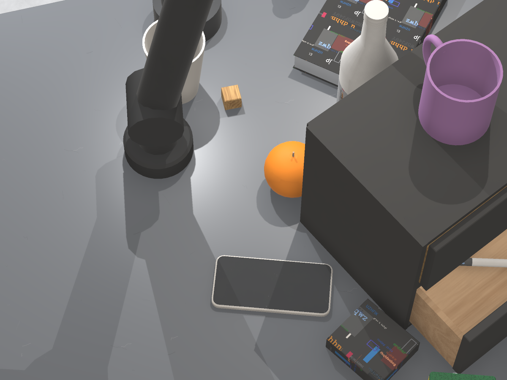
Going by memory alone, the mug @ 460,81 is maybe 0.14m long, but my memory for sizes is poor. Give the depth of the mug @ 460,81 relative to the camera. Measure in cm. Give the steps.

True span ≈ 12.8 cm
Endpoints: (451, 144), (465, 39)
Span in the image = √((465 − 451)² + (144 − 39)²) = 106 px
Focal length ≈ 1430 px
Depth = focal length × true span ÷ span in the image = 1430 × 12.8 ÷ 106 = 172.7 cm
